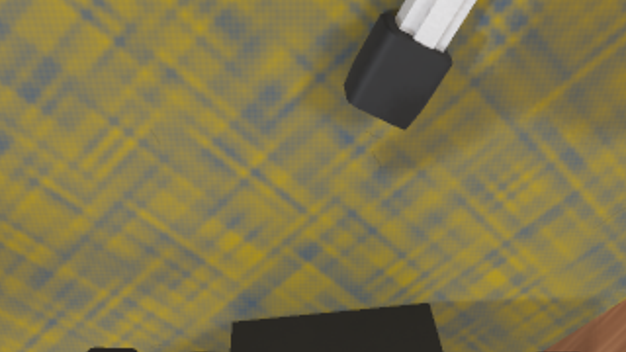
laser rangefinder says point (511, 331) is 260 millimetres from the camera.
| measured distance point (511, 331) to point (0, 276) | 190 millimetres |
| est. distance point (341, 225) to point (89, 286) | 92 millimetres |
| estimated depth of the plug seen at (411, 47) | 180 millimetres |
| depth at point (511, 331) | 260 millimetres |
